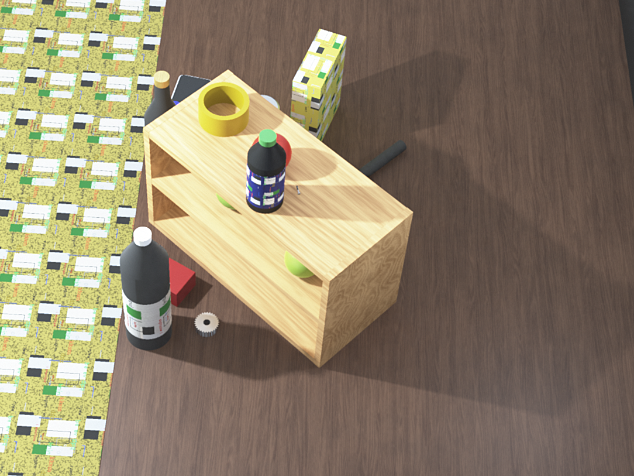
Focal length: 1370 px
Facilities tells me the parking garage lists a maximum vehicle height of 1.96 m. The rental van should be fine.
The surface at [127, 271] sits 2.43 m from the camera.
